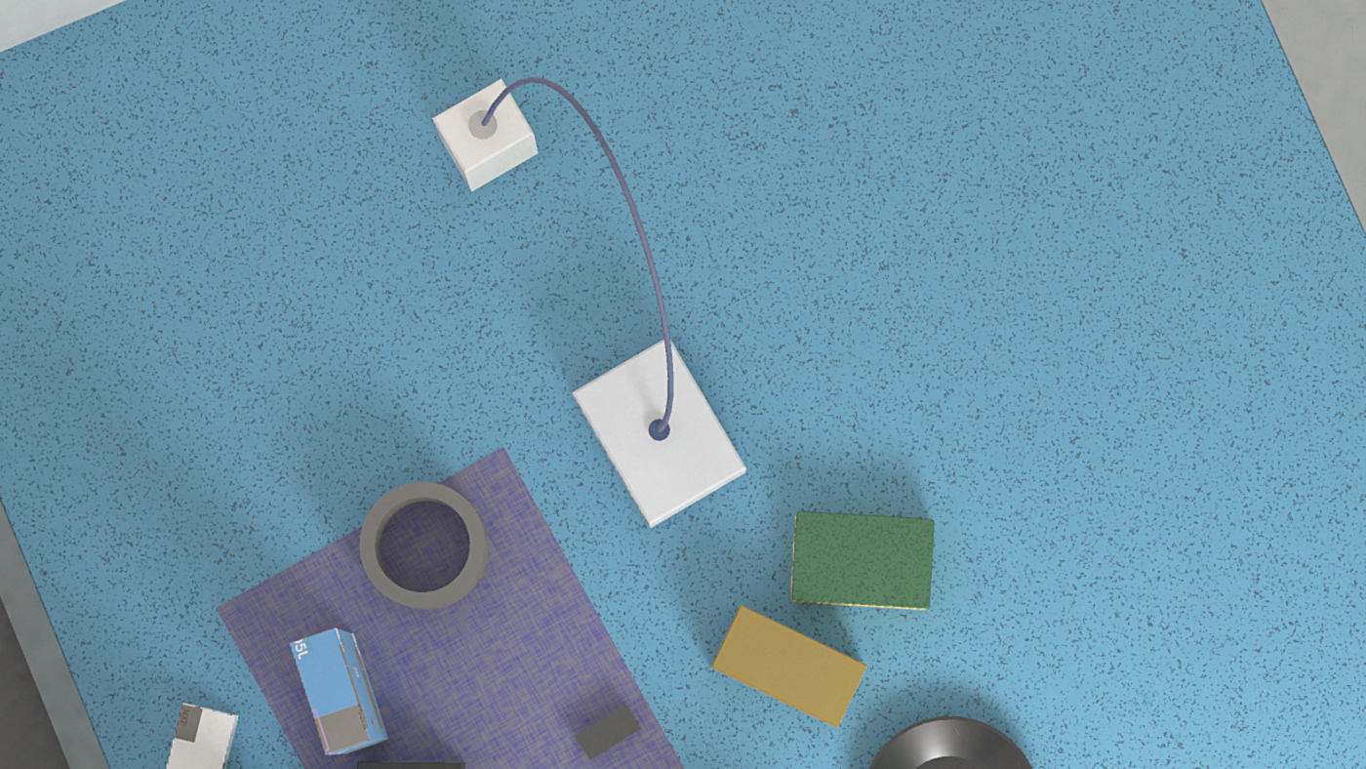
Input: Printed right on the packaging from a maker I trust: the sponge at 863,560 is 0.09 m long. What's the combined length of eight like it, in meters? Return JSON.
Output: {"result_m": 0.72}
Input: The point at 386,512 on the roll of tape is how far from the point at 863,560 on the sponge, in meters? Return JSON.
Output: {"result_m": 0.31}
